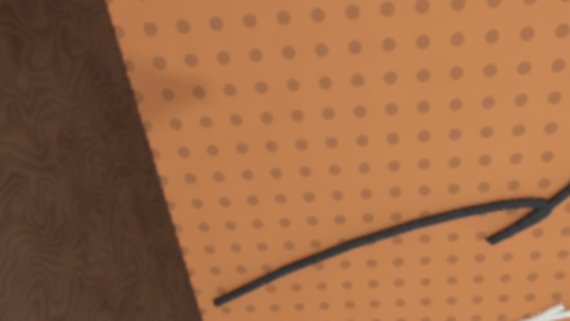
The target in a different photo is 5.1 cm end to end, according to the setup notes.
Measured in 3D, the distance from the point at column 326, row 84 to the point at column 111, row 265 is 45.4 cm.
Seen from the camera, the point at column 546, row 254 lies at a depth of 33.2 cm.
